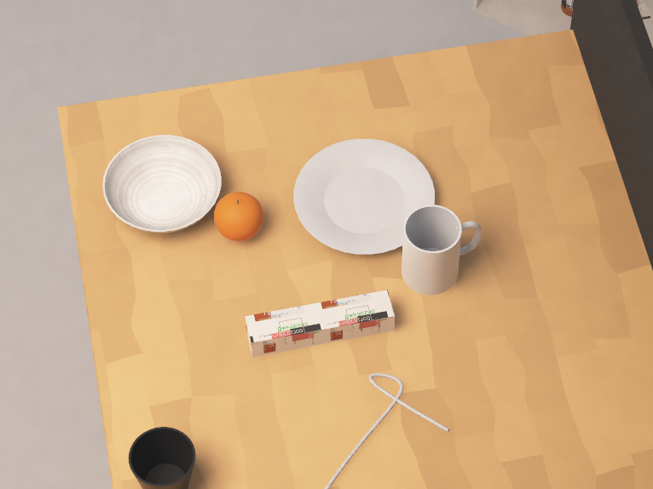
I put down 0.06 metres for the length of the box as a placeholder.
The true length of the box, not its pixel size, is 0.2 metres.
